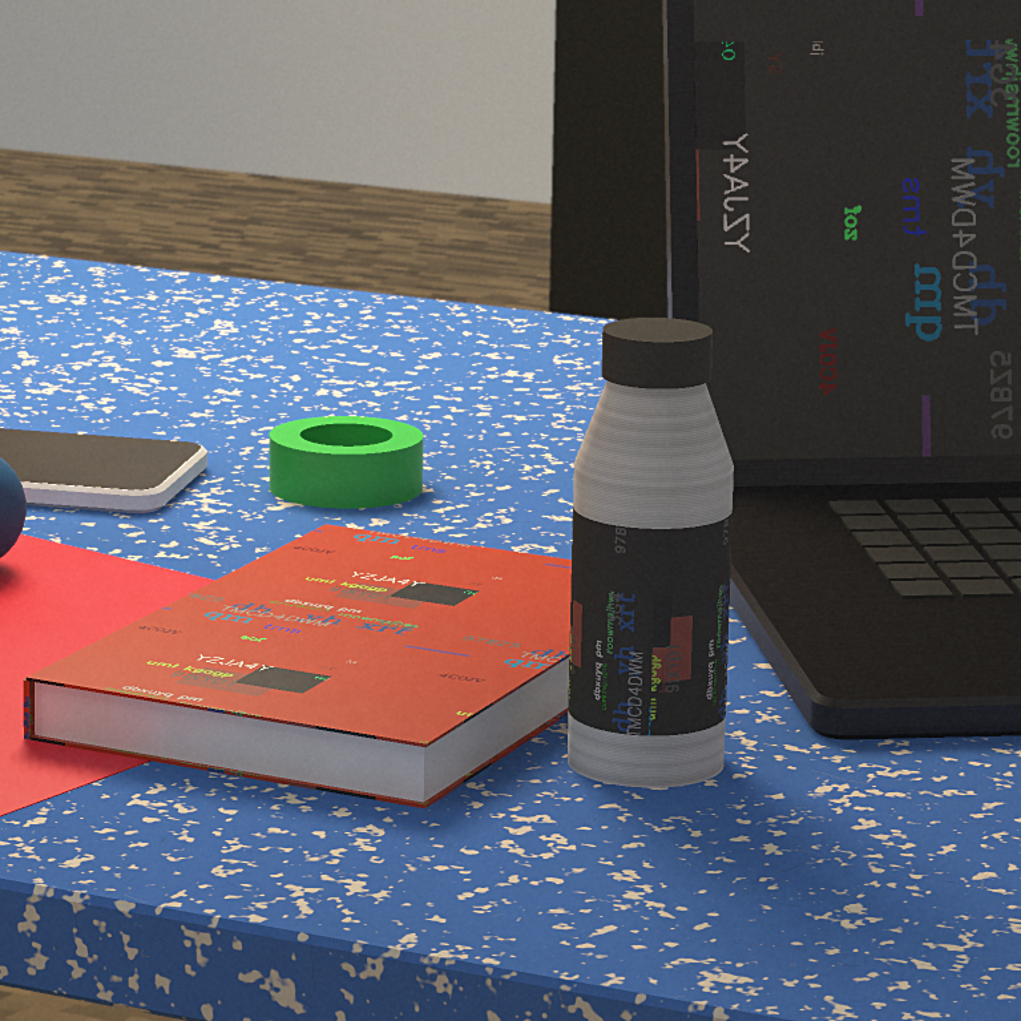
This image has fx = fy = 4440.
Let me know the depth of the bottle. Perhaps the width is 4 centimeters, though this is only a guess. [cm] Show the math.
Actual size ≈ 4.3 cm
Edge pixels: (571, 550), (729, 554)
Apparent size = √((729 − 571)² + (554 − 550)²) = 158 px
Depth = focal length × actual size / apparent size = 4440 × 4.3 / 158 = 120.8 cm
